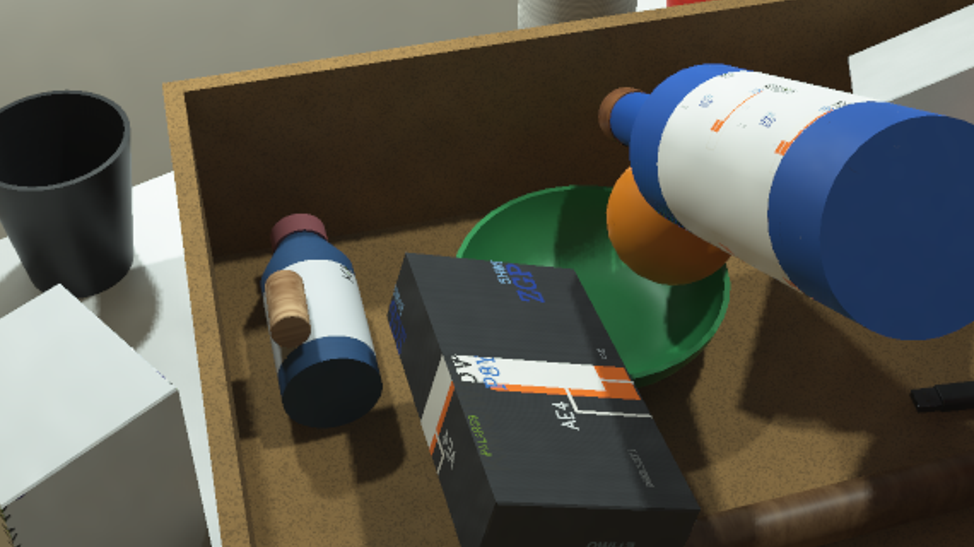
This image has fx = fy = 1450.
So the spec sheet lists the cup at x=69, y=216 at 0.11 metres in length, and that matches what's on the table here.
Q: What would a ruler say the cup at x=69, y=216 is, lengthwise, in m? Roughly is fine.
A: 0.11 metres
